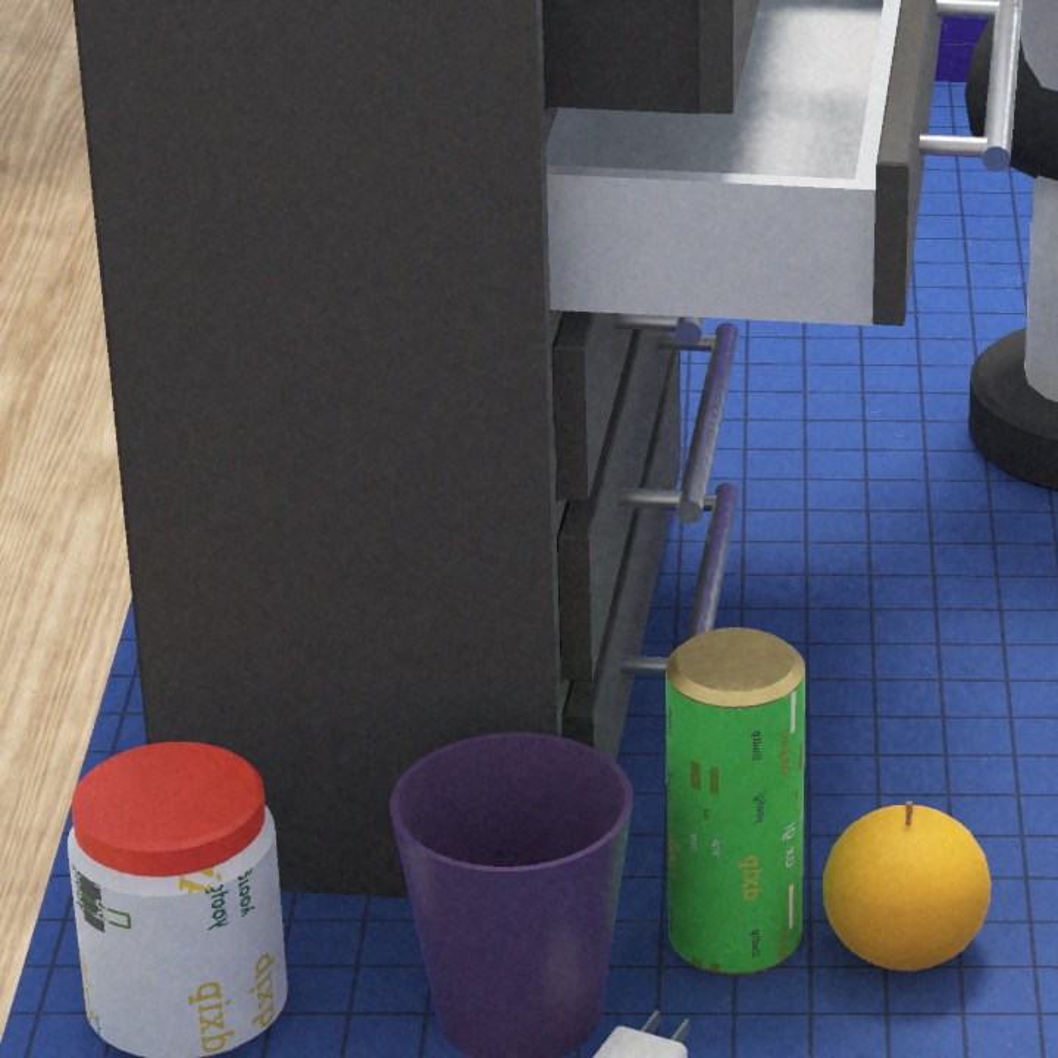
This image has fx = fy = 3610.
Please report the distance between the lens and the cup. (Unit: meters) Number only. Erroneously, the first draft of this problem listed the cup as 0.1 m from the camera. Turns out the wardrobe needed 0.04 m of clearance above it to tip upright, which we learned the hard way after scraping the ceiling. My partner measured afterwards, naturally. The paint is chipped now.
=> 1.32
